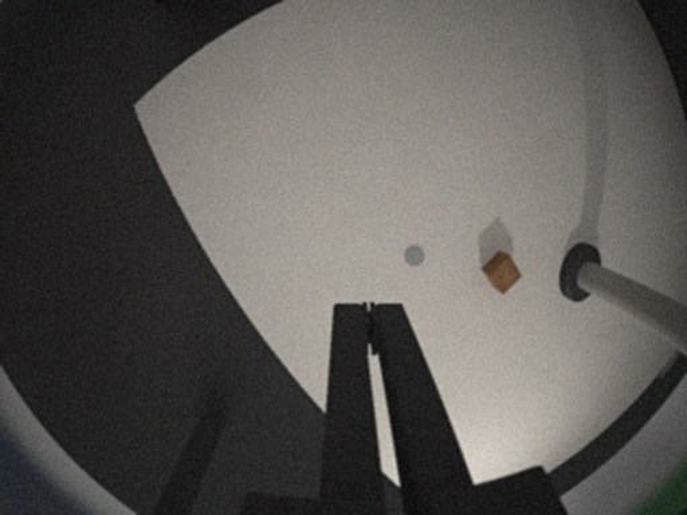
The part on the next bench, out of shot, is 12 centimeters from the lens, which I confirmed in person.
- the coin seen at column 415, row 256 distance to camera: 30.3 centimeters
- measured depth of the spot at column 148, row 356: 108 centimeters
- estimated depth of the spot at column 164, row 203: 90.3 centimeters
